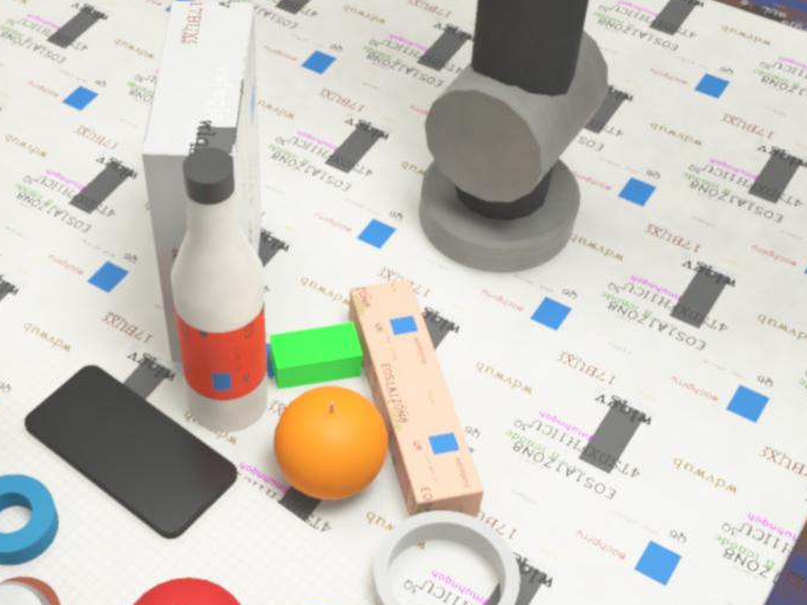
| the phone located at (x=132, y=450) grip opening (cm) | 7 |
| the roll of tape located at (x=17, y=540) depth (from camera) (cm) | 79 |
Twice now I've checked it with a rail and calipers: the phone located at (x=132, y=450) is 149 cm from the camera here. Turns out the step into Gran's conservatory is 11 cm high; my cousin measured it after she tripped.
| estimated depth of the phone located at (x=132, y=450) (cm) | 149 |
